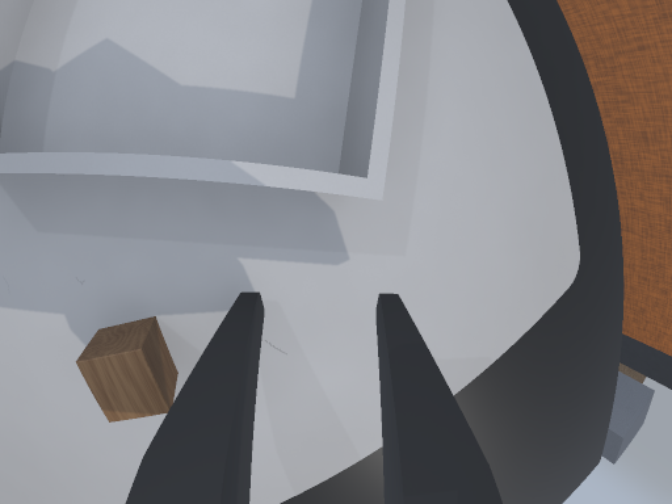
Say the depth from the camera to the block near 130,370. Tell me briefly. The depth is 83 millimetres.
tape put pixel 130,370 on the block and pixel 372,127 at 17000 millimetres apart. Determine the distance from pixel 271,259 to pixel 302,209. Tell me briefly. They're about 21 millimetres apart.
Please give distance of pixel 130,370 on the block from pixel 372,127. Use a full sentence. Roughly 103 millimetres. The 17000 millimetres figure must have the wrong number or unit.
